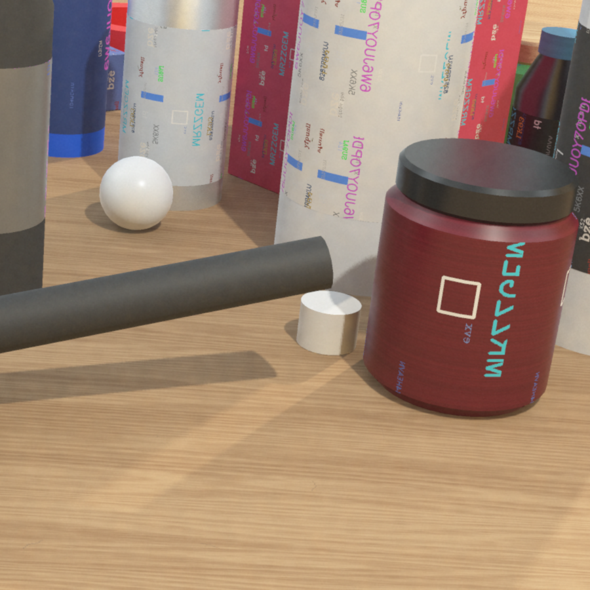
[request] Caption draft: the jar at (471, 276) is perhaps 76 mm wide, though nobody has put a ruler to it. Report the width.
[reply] 80 mm
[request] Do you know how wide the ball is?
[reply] 39 mm
